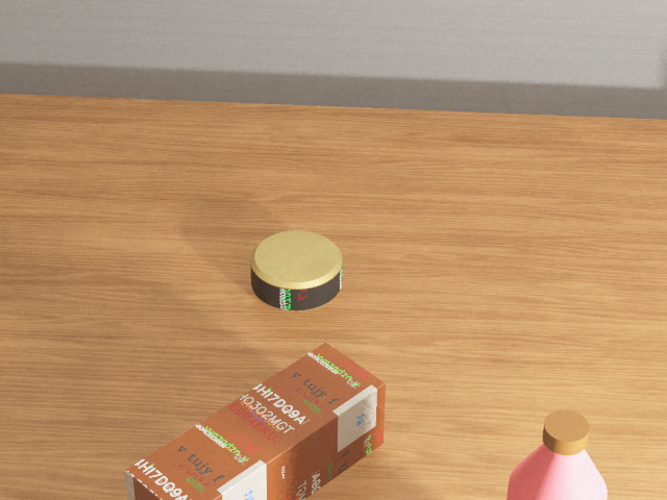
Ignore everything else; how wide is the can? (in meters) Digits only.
0.08
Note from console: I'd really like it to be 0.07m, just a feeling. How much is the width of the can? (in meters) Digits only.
0.08
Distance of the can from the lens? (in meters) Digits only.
1.41
